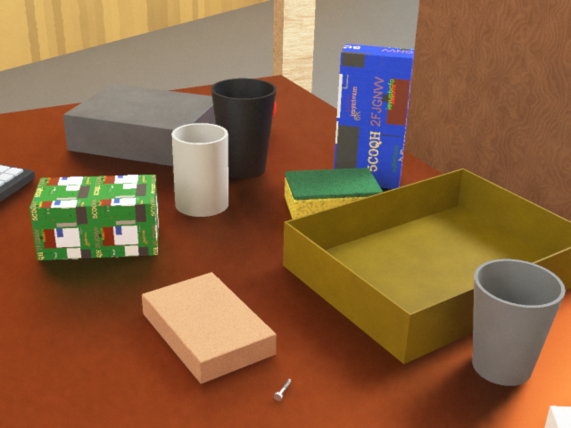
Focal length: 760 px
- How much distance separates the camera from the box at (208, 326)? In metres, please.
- Around 0.672 m.
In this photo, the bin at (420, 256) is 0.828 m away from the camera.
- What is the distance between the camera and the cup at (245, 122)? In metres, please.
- Around 0.95 m.
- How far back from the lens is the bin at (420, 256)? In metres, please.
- 0.828 m.
